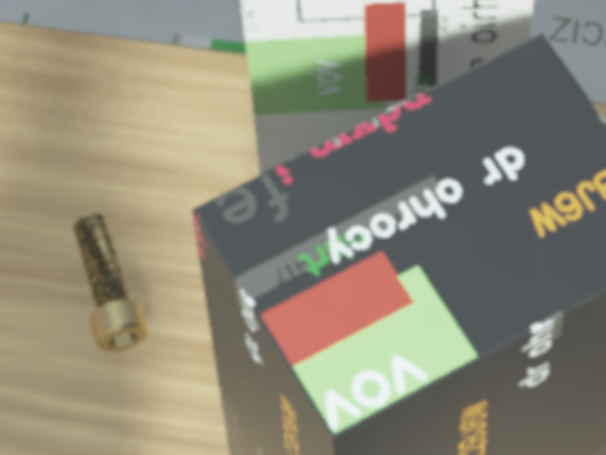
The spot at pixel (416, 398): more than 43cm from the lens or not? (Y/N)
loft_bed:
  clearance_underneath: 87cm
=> Y
